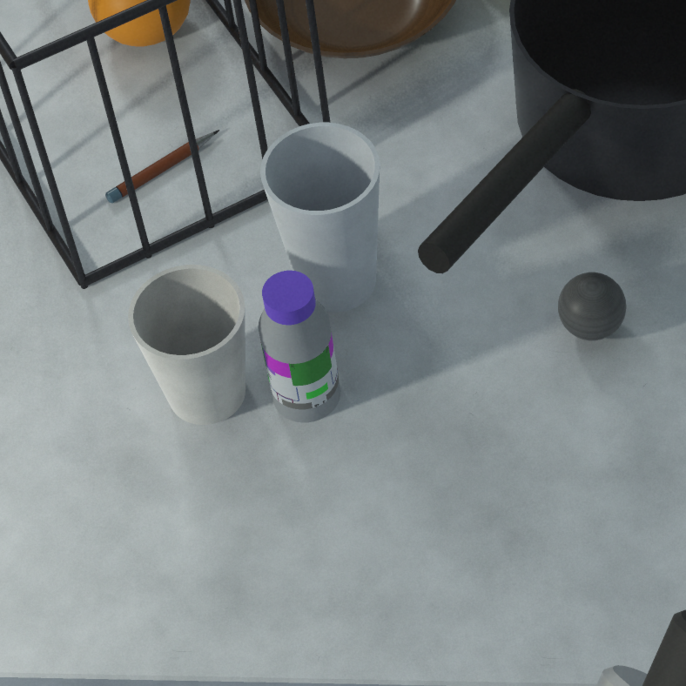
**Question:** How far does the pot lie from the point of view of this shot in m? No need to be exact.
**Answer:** 1.5

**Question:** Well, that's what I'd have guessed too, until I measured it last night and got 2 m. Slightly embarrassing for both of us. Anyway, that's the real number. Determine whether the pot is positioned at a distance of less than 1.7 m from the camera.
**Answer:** no

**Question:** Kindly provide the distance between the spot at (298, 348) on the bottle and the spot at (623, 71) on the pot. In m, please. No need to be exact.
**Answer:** 0.5

